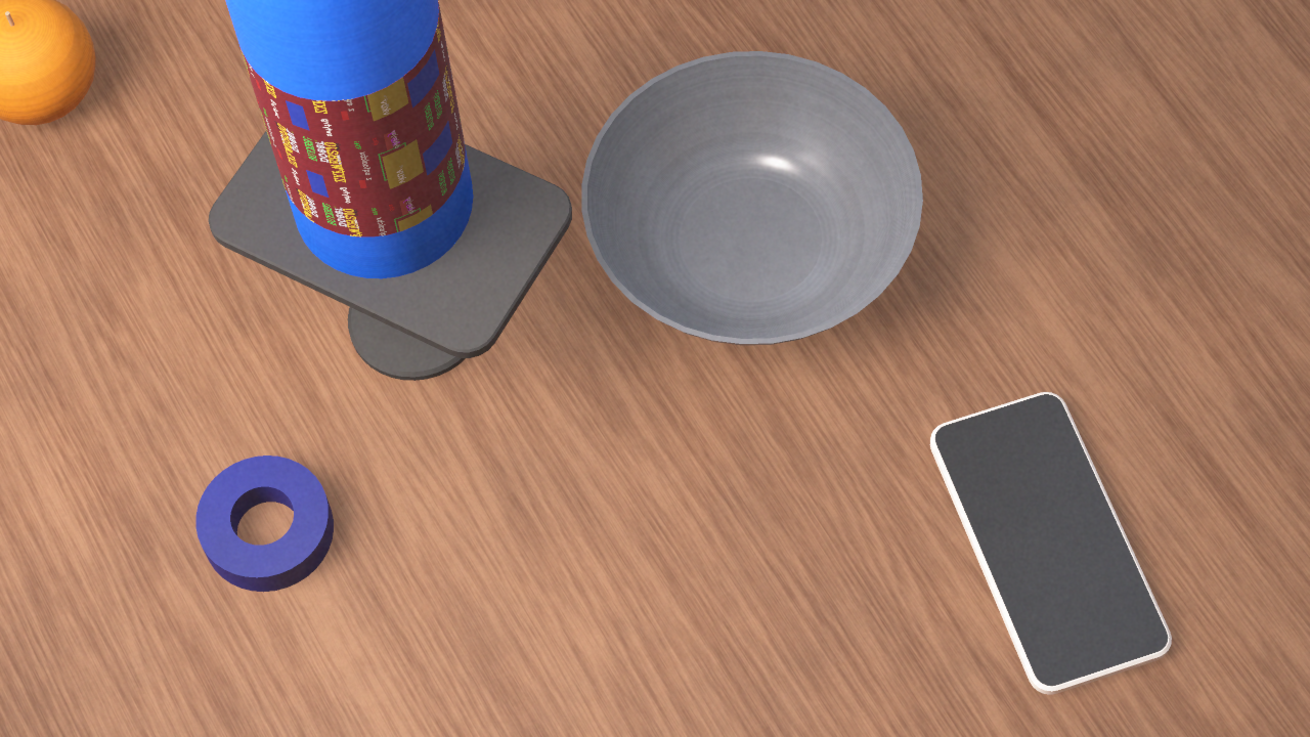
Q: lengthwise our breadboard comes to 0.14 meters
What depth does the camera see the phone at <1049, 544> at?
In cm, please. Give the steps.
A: Real span ≈ 15.2 cm
Opposite edges: (993, 407), (1108, 676)
Span in the image = sqrt((1108 - 993)^2 + (676 - 407)^2) = 293 px
Focal length ≈ 2430 px
Depth = focal length * real span / span in the image = 2430 * 15.2 / 293 = 126.1 cm
